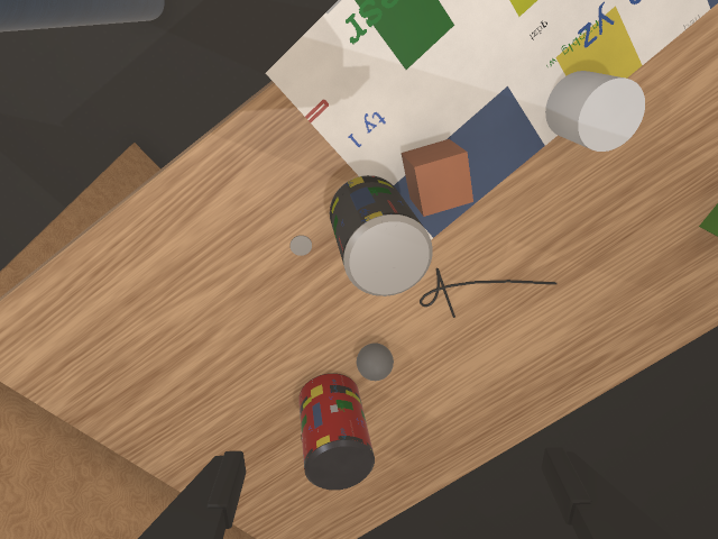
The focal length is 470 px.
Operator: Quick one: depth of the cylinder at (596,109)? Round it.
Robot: 16 inches
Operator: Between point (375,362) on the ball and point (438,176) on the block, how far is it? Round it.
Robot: 9 inches
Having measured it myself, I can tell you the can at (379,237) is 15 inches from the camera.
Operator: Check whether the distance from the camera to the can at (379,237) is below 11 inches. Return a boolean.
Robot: False
